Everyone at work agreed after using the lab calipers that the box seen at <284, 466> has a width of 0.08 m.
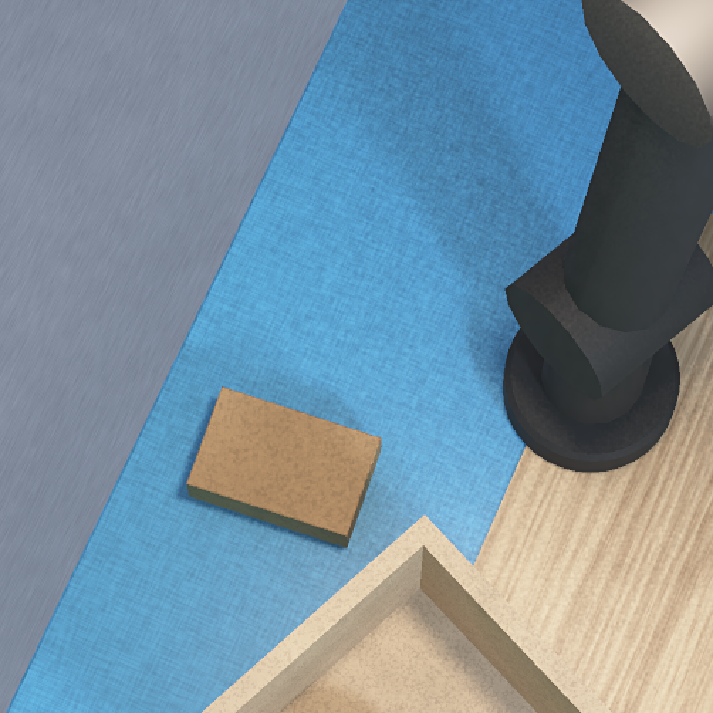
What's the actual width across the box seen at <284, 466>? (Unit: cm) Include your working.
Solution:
True size ~ 8.0 cm (from the question)
Answer: 8.0 cm
